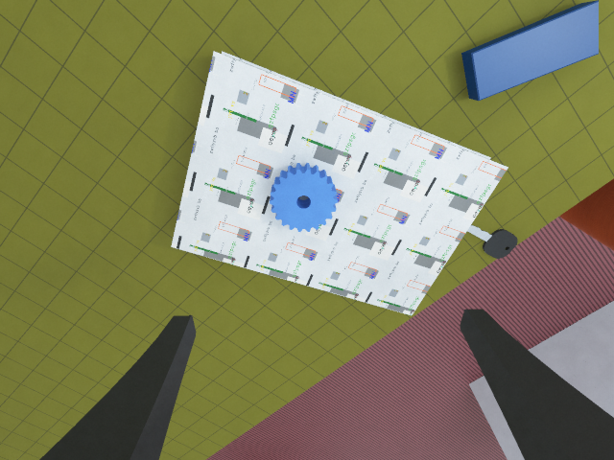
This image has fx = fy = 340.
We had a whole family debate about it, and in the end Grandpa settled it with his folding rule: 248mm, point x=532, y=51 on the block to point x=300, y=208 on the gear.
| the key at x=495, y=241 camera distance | 414mm |
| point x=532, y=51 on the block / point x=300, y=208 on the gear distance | 248mm |
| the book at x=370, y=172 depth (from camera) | 337mm |
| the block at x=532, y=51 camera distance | 303mm |
